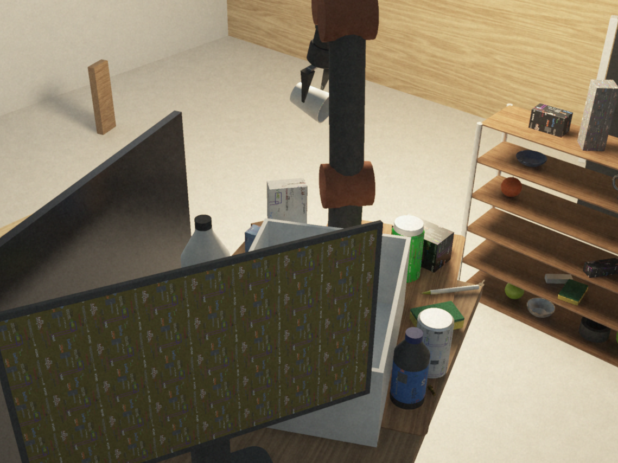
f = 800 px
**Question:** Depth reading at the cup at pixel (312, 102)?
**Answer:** 2.1 metres

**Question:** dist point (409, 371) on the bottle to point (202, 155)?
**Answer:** 2.9 metres

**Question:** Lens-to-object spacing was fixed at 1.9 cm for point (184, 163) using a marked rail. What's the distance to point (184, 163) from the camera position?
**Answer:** That 1.9 cm doesn't fit this picture. I'd estimate 1.9 metres.

